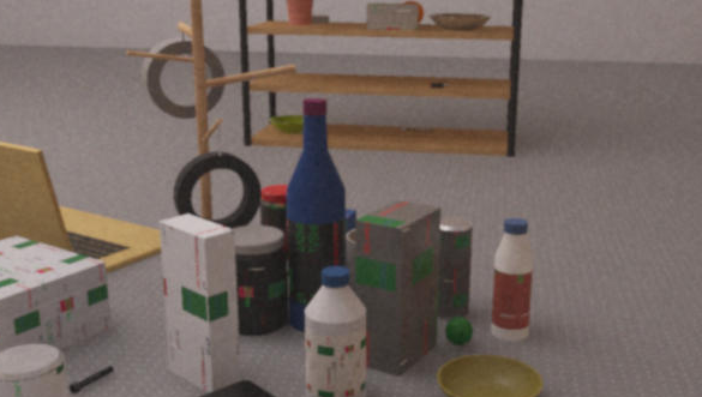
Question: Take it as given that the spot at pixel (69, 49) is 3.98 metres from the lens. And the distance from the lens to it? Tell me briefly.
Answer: It's 3.98 metres away.

